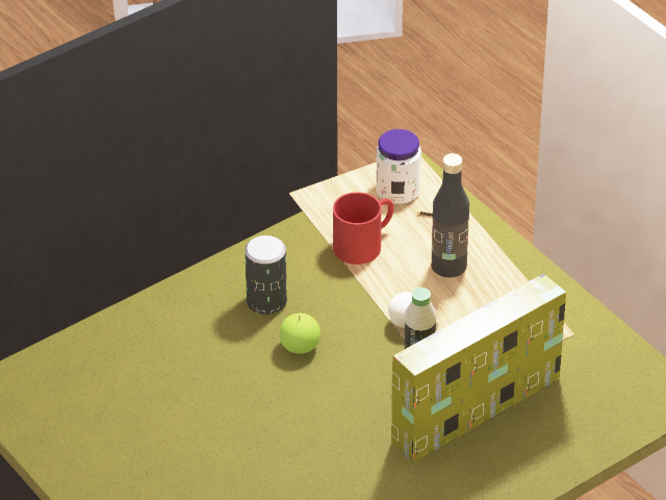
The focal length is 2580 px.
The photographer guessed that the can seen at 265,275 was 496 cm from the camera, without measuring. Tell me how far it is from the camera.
Approximately 414 cm.
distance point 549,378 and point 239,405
About 49 cm apart.
